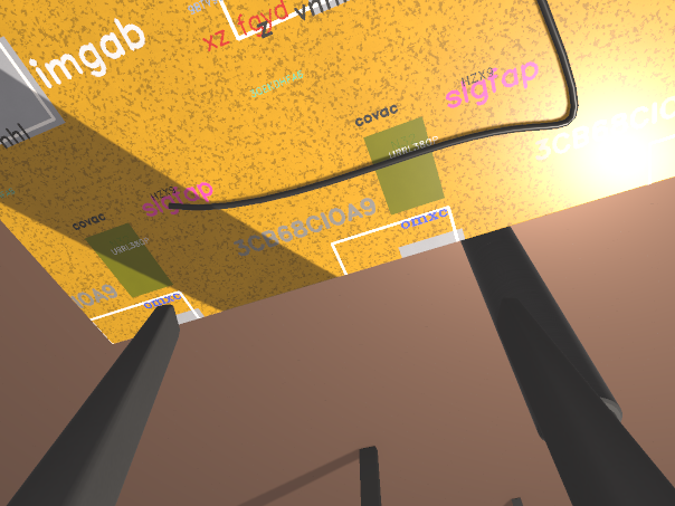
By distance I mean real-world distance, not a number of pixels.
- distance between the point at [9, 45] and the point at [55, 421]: 1807 millimetres
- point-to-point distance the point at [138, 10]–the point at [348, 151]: 169 millimetres
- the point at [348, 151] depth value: 349 millimetres
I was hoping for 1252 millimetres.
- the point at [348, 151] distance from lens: 349 millimetres
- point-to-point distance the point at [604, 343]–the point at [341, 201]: 1412 millimetres
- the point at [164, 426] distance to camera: 1716 millimetres
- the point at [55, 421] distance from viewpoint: 1708 millimetres
